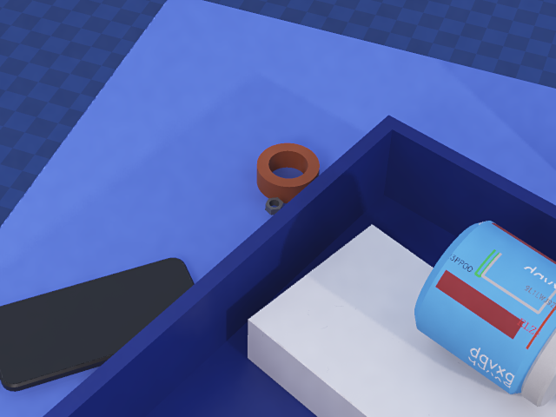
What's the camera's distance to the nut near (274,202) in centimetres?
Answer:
Roughly 94.1 centimetres.
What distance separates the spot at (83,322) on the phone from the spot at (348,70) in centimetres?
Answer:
Roughly 36.2 centimetres.
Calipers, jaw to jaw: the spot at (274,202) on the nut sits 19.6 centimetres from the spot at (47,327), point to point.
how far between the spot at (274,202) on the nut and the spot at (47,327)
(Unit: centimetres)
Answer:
19.6 centimetres.
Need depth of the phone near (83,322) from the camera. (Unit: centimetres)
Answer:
Roughly 79 centimetres.
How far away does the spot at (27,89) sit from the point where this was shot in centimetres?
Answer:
Roughly 205 centimetres.
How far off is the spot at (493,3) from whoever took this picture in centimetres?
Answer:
Roughly 225.6 centimetres.
